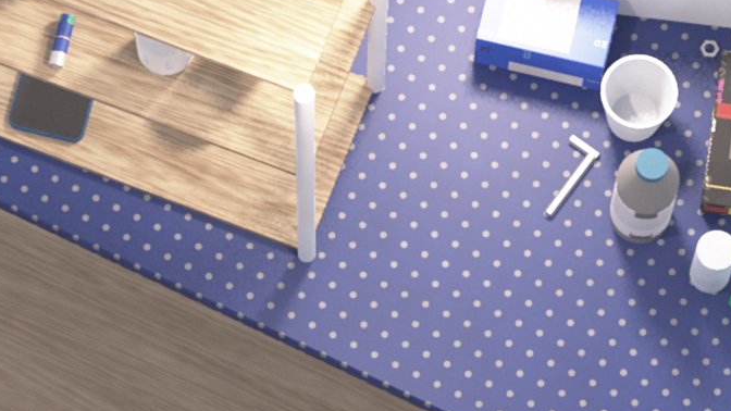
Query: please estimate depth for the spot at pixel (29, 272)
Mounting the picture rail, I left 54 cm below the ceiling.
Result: approximately 521 cm
